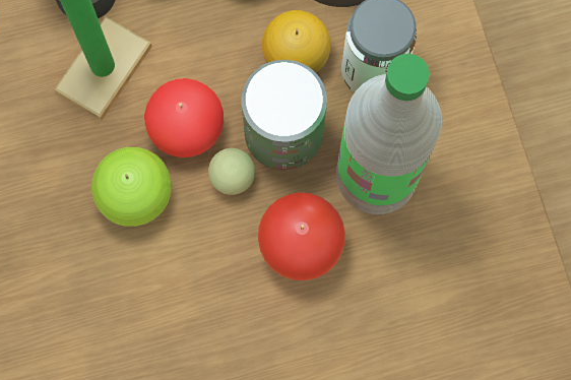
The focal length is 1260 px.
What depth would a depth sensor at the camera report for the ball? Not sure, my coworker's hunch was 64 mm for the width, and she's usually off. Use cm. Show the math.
Physical span ≈ 4.1 cm
Endpoints: (208, 171), (254, 171)
Span in pixels = 254 − 208 = 46 px
Distance = focal length × physical span ÷ span in pixels = 1260 × 4.1 ÷ 46 = 112.3 cm
